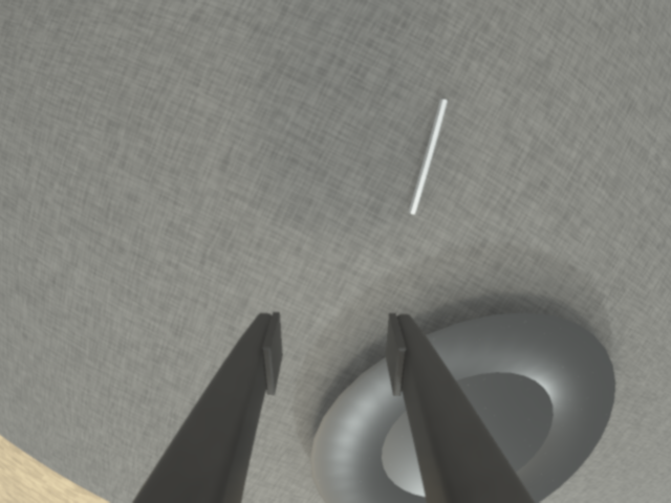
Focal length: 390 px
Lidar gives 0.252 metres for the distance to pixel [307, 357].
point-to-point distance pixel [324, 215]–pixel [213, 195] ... 0.066 metres
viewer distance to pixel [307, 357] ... 0.252 metres
